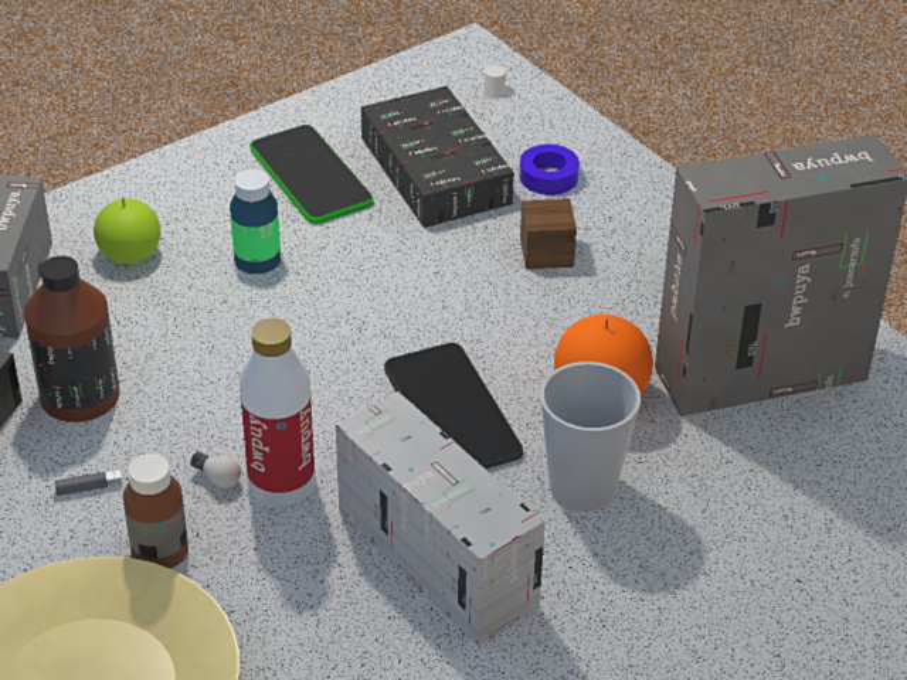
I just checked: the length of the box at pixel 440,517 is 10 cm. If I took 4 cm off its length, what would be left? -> 6 cm
